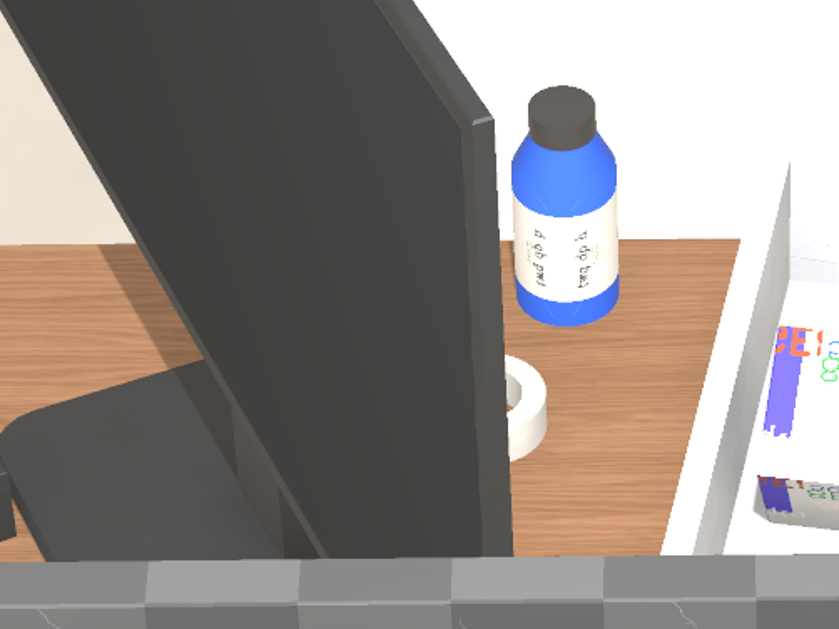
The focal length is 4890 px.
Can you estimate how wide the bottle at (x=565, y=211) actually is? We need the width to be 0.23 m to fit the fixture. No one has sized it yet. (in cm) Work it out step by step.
Distance ≈ 217.5 cm
Edge pixels: (514, 207), (616, 204)
Apparent size = √((616 − 514)² + (207 − 204)²) = 102 px
Real size = distance × apparent size / focal length = 217.5 × 102 / 4890 = 4.5 cm
